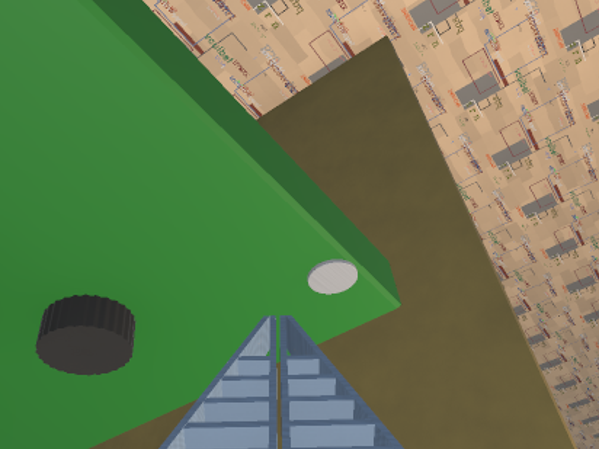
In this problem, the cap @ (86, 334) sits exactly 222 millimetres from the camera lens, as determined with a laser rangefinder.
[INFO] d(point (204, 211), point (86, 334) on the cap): 71 millimetres.
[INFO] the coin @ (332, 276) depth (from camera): 235 millimetres.
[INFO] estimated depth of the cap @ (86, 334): 222 millimetres.
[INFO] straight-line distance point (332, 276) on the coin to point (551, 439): 345 millimetres.
